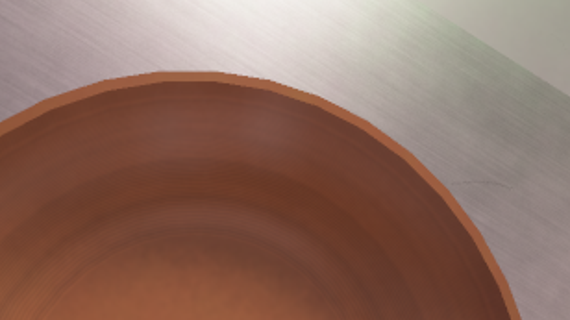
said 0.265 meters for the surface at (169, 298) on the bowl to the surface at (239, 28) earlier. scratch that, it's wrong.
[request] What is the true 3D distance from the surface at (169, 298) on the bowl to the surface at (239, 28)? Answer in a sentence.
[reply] It comes to 0.089 meters.
